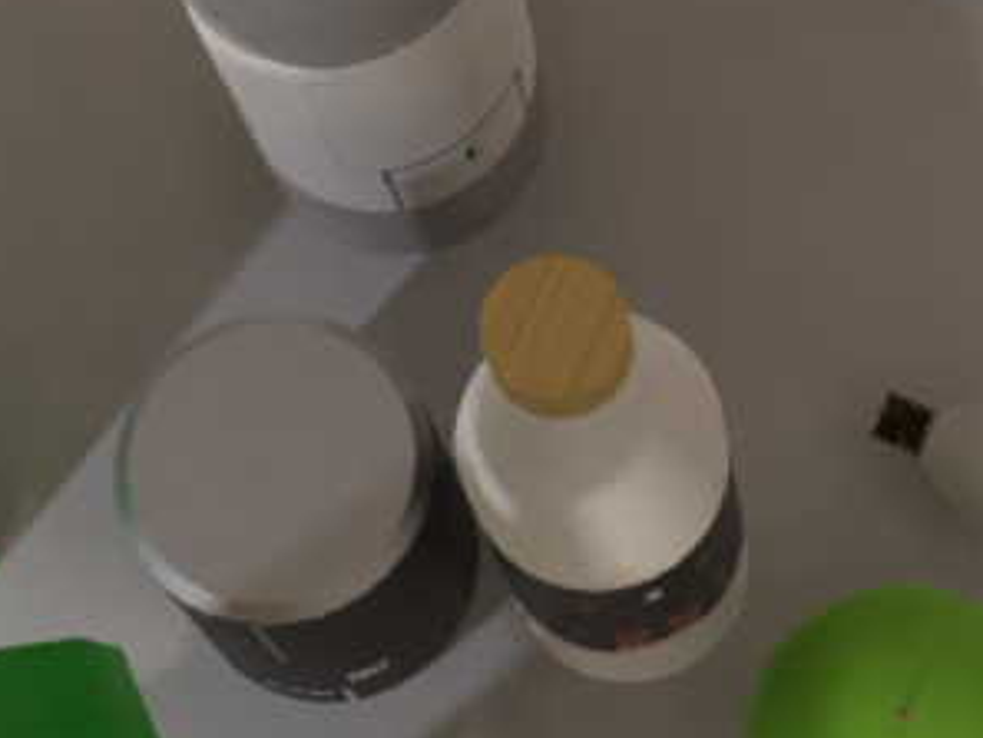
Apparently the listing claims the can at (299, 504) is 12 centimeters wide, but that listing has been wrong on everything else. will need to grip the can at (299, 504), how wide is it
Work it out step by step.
Distance from the camera ≈ 92.5 cm
Opposite edges: (183, 611), (422, 401)
Size in pixels = √((422 − 183)² + (611 − 401)²) = 318 px
Focal length ≈ 4040 px
Real size = distance from the camera × size in pixels ÷ focal length = 92.5 × 318 ÷ 4040 = 7.3 cm
